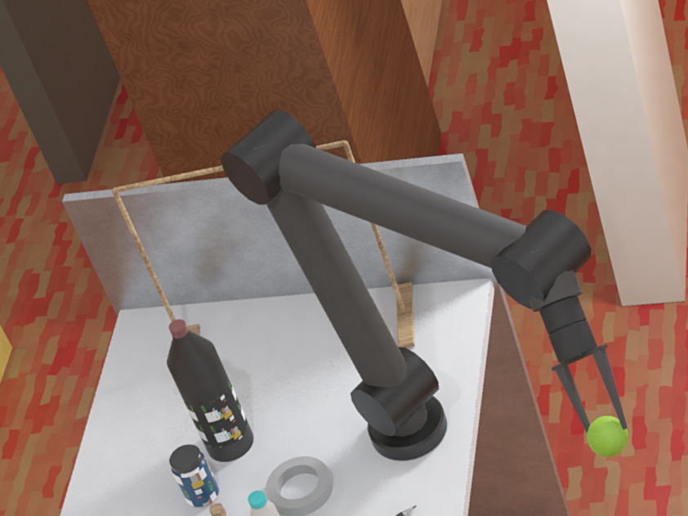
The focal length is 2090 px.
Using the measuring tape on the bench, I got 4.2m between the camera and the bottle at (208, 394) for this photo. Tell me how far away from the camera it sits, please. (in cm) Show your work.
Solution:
Distance from the camera: about 420.0 cm (given)
Answer: 420.0 cm
